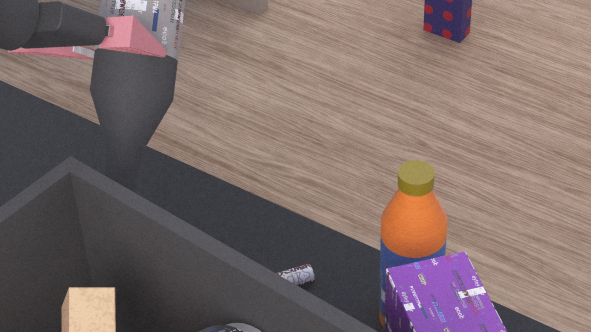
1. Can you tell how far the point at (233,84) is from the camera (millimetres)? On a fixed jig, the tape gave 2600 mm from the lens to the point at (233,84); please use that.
2600 mm
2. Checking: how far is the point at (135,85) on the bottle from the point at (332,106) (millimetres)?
1496 mm
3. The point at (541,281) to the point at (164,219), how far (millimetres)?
1386 mm
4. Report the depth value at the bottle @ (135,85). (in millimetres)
1057 mm
